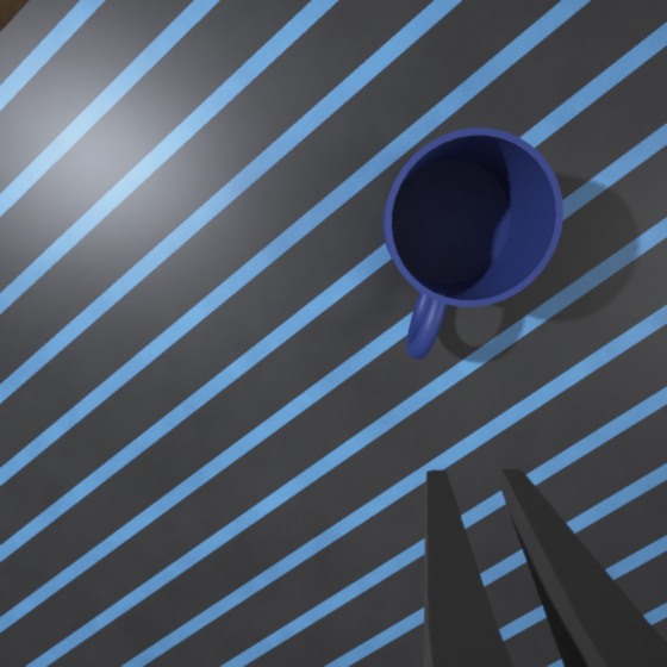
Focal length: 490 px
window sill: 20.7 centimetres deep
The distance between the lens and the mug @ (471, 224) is 28.9 centimetres.
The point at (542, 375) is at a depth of 30.8 centimetres.
